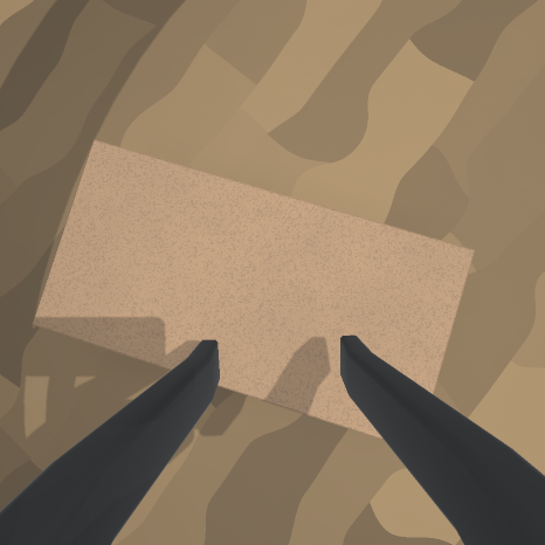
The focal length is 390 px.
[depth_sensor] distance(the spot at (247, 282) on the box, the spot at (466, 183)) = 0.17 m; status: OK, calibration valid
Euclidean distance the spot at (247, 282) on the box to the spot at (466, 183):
0.17 m
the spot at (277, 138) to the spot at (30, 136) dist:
0.18 m
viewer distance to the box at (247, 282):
0.18 m
